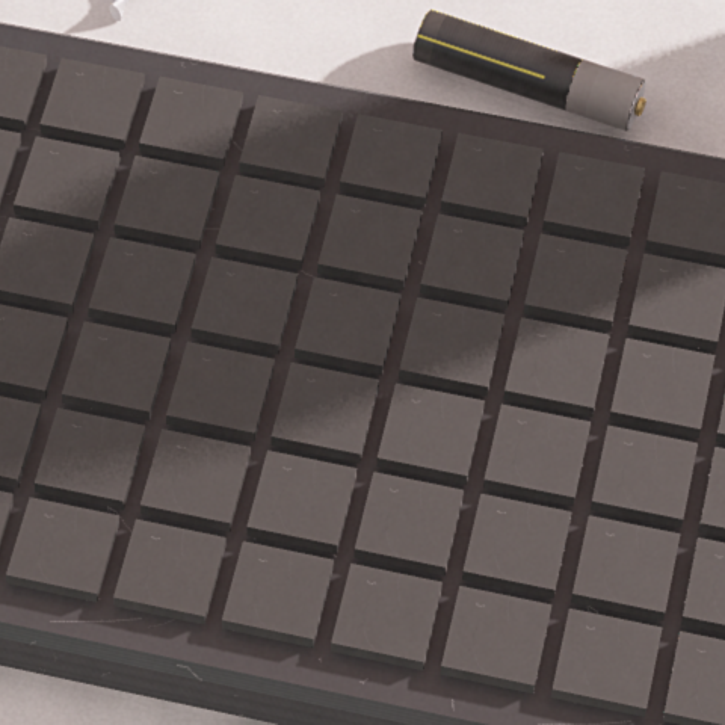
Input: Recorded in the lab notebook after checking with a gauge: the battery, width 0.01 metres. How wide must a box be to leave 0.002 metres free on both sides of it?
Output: 0.014 metres
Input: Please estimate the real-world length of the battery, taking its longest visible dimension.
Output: roughly 0.044 metres
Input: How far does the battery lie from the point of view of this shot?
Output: roughly 0.681 metres
